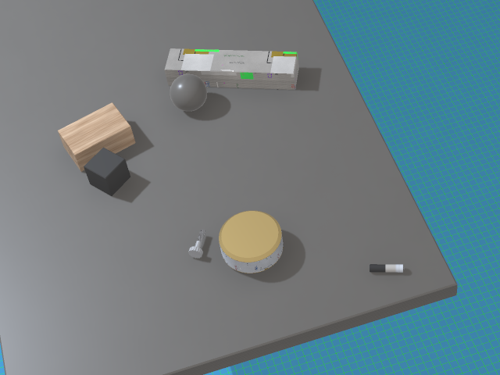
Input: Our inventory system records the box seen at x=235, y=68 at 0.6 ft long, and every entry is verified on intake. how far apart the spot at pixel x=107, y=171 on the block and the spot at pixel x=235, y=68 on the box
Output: 0.8 ft
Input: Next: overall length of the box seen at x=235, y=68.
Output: 0.6 ft
